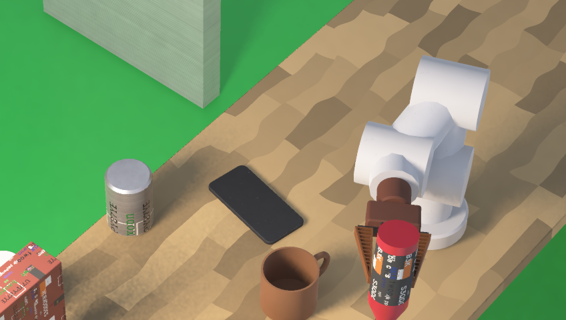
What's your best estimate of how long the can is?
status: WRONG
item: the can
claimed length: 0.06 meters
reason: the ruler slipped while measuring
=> 0.13 meters.
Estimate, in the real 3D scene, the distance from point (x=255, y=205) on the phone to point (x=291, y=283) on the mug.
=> I get 0.16 meters.
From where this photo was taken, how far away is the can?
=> Roughly 2.86 meters from the viewpoint.
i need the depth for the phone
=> The depth is 2.98 meters.
